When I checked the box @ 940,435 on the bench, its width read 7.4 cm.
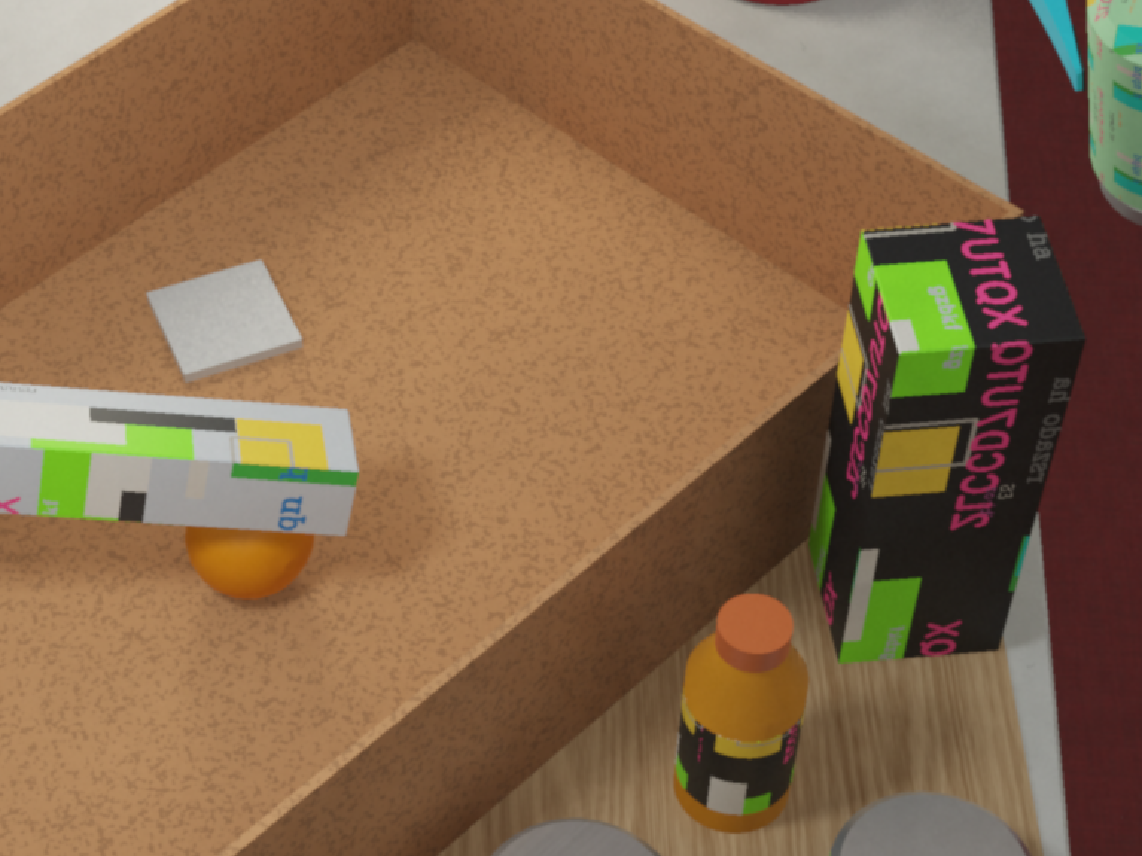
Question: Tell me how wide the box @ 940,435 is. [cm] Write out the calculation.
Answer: Real size ≈ 7.4 cm (given)
So the width is 7.4 cm.
